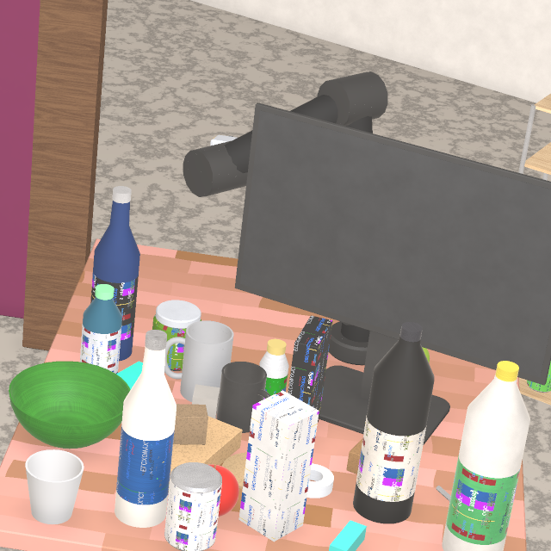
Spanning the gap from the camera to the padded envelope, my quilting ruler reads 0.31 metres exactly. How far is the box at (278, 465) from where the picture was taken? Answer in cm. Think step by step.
True span ≈ 21.5 cm
Opposite edges: (267, 537), (288, 393)
Apparent span = √((288 - 267)² + (537 - 393)²) = 146 px
Focal length ≈ 1810 px
Distance = focal length × true span / apparent span = 1810 × 21.5 / 146 = 266.5 cm
